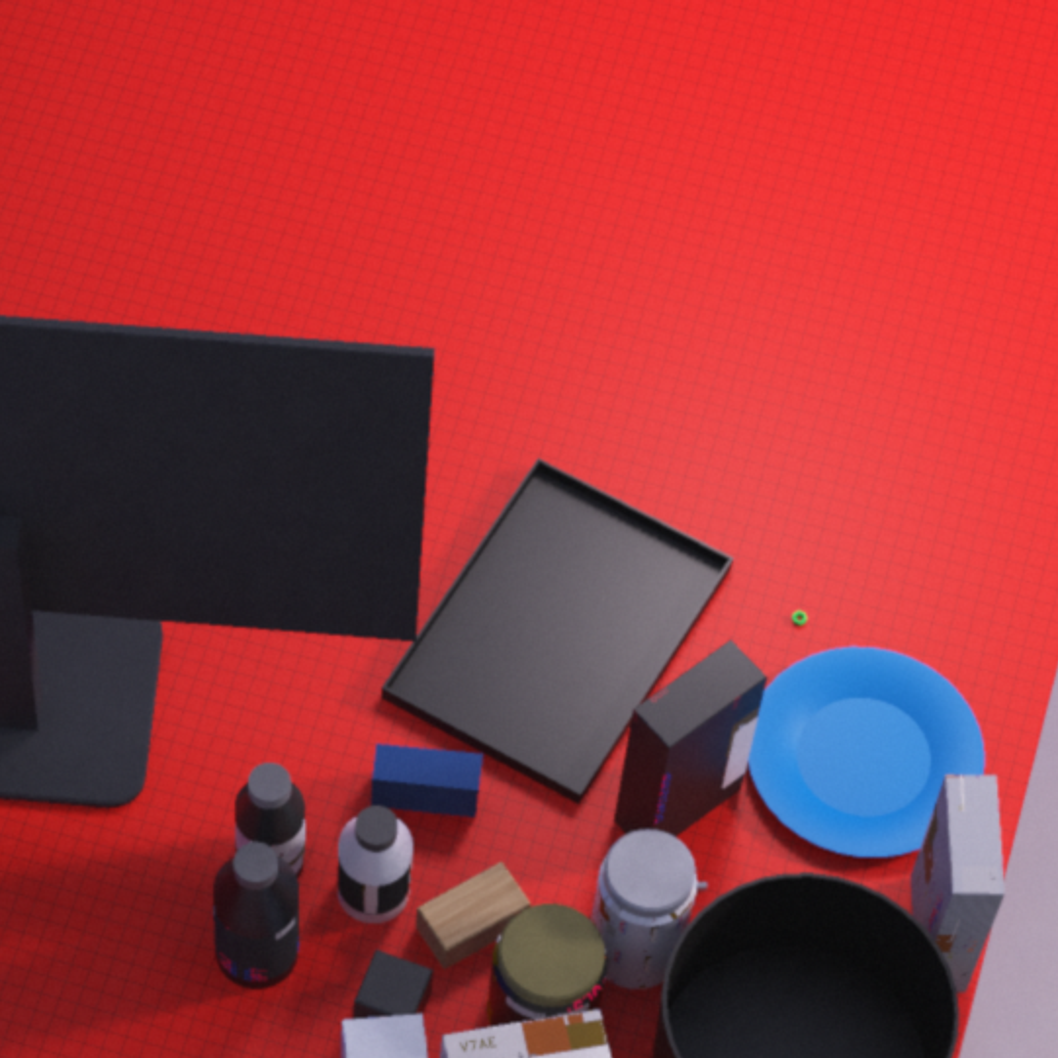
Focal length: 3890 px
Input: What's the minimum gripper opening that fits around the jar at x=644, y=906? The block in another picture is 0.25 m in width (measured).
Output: Roughly 0.07 m.
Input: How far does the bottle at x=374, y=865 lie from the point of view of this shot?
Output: I'd estimate 2.73 m.
